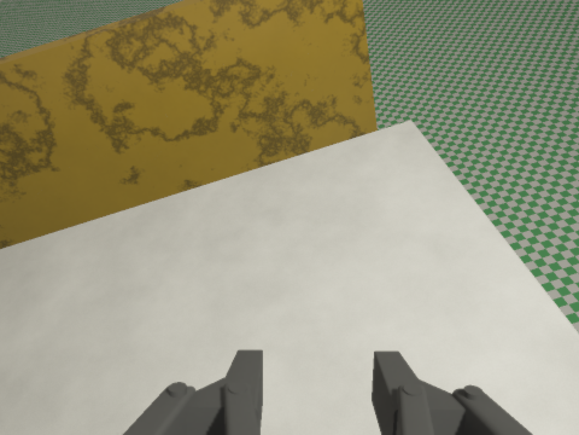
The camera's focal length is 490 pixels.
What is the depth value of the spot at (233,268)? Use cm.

Maybe 39.4 cm.

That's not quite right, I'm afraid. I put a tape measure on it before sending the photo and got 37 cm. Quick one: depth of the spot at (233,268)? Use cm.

37 cm.

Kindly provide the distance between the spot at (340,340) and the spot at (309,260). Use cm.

It comes to 7.1 cm.

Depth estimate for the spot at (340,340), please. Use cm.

30.7 cm from the camera.

